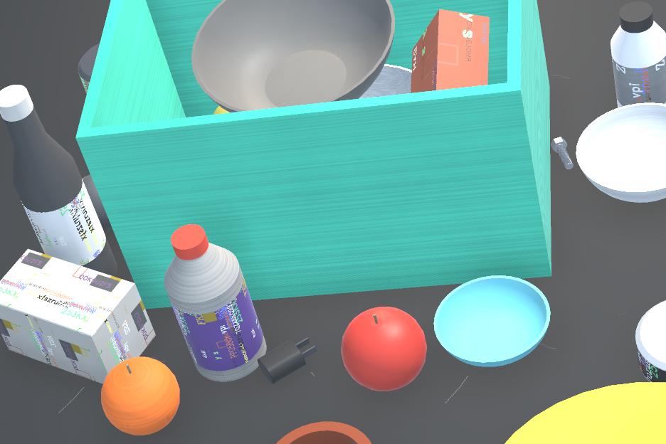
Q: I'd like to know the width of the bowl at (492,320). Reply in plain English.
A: Somewhere near 10 cm.
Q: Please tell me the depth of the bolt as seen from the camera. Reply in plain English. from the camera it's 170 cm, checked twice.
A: 170 cm.
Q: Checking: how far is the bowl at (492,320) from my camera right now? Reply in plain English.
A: The camera is 158 cm from the bowl at (492,320).
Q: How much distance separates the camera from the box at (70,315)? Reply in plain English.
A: The depth is 161 cm.
